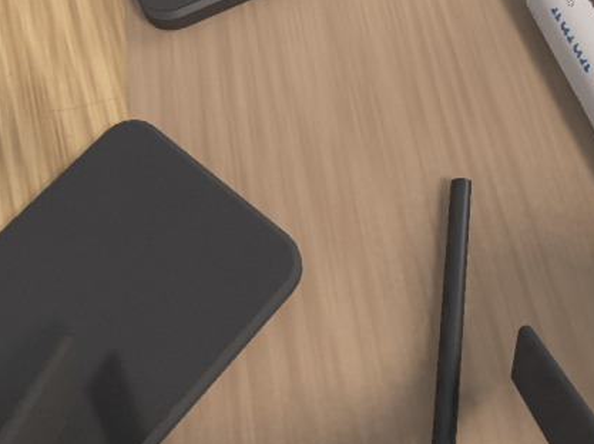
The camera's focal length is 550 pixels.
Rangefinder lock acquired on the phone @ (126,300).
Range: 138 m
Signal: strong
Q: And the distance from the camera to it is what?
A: 138 m can't be right. It looks like about 138 millimeters.
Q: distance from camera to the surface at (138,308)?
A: 137 millimeters
